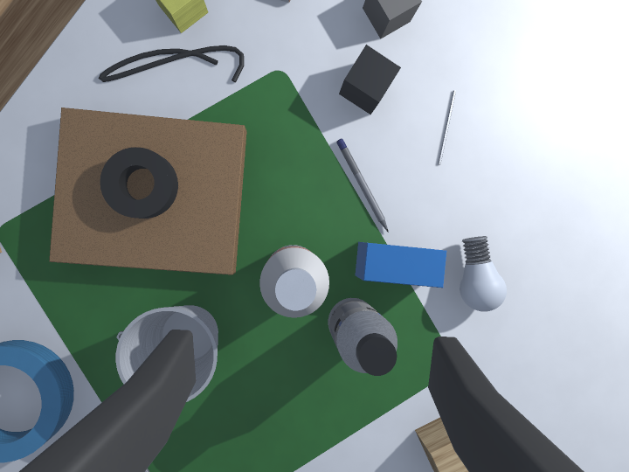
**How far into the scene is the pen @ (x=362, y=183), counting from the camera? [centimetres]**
42 centimetres

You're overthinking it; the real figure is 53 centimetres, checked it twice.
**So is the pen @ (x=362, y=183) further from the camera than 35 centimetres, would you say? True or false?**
true

